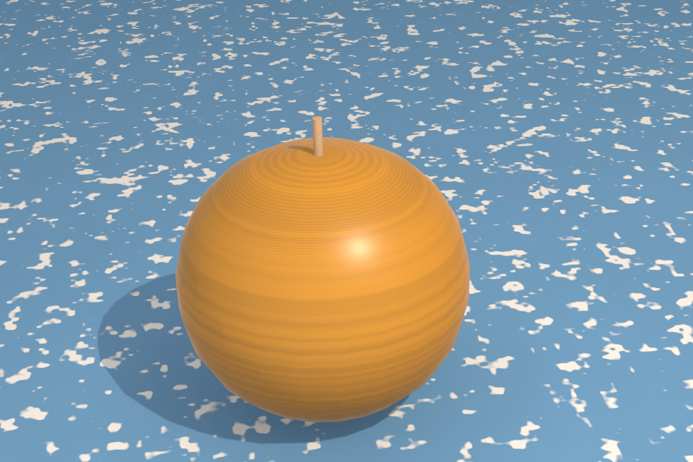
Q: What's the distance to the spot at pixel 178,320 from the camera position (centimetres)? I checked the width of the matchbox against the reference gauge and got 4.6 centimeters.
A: Close to 39.1 centimeters.
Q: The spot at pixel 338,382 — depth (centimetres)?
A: Estimated at 30.7 centimeters.
